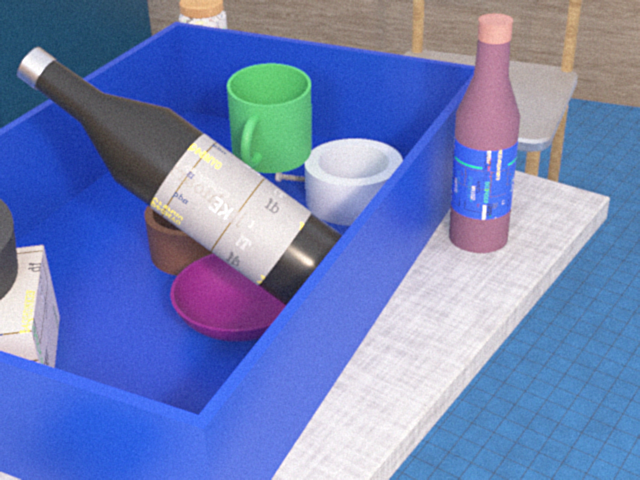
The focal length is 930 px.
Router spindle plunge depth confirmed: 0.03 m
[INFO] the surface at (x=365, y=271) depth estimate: 0.78 m
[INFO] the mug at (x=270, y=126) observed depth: 0.94 m
